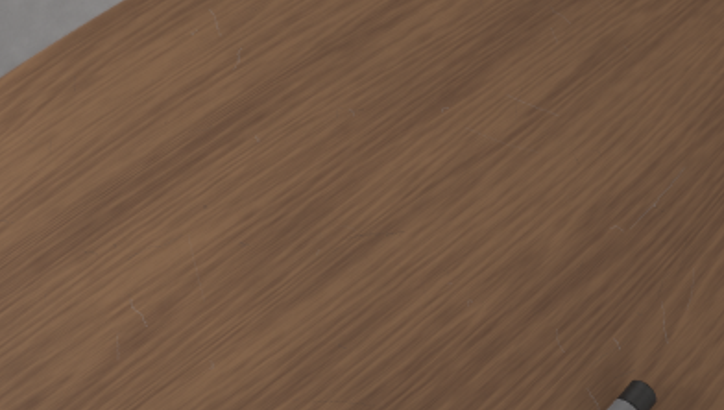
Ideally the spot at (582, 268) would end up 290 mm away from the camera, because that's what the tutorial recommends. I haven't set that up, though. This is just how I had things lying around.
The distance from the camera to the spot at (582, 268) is 276 mm.
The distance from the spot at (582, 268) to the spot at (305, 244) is 113 mm.
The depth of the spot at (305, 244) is 278 mm.
